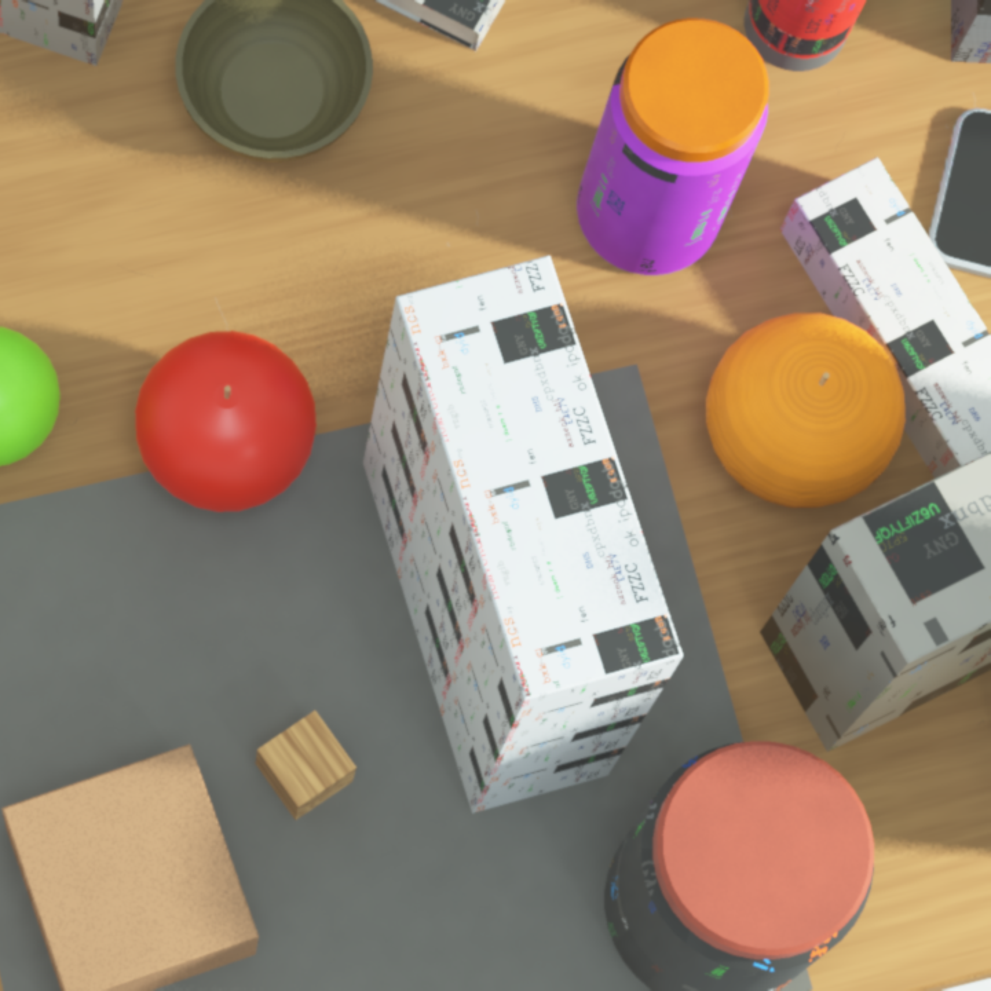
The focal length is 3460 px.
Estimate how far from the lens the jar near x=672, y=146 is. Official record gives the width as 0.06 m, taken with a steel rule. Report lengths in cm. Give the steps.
Physical size = 6.0 cm (your figure)
Endpoints: (600, 122), (743, 170)
Apparent size = sqrt((743 - 600)^2 + (170 - 122)^2) = 151 px
Depth = focal length * physical size / apparent size = 3460 * 6.0 / 151 = 137.5 cm
